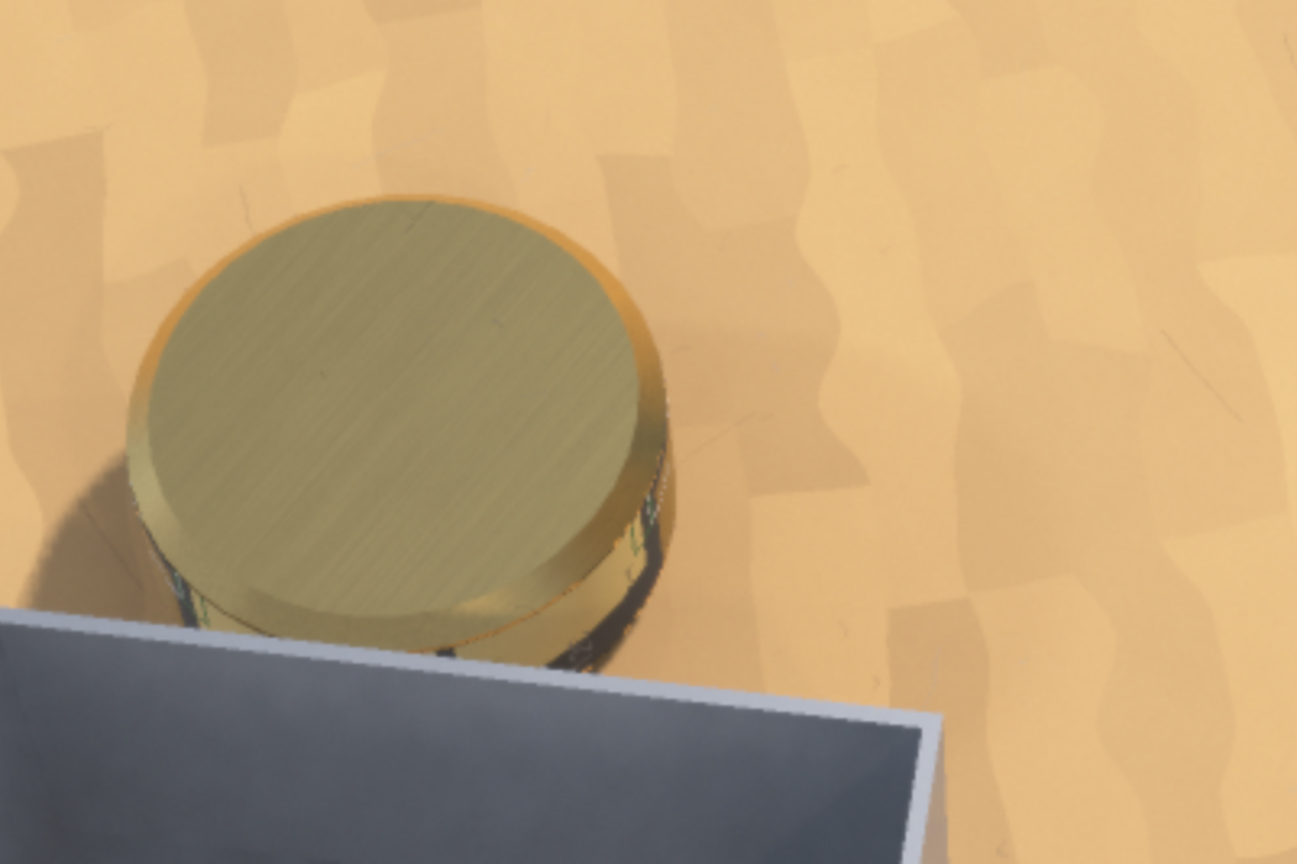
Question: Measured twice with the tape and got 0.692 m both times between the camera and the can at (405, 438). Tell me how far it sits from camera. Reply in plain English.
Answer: The can at (405, 438) has a depth from the camera of 0.692 m.

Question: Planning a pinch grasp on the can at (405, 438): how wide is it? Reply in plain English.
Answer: The width of the can at (405, 438) is 0.072 m.

